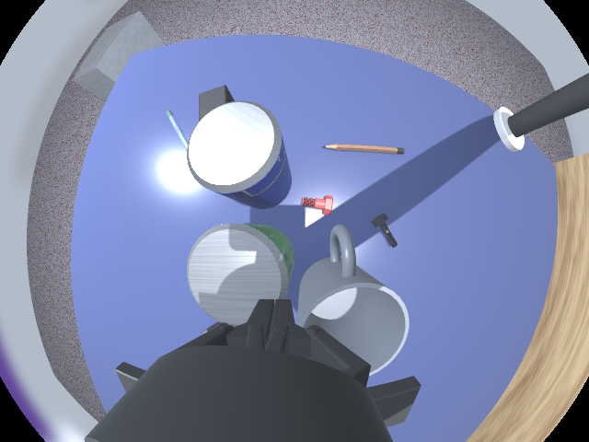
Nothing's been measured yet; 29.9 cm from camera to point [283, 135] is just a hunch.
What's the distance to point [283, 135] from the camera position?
24.1 cm

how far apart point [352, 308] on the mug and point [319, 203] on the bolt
13 cm

